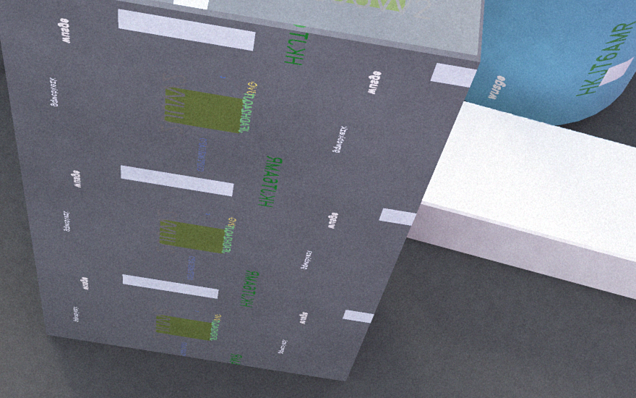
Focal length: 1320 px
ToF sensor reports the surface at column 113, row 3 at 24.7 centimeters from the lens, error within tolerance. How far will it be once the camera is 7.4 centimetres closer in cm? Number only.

17.3

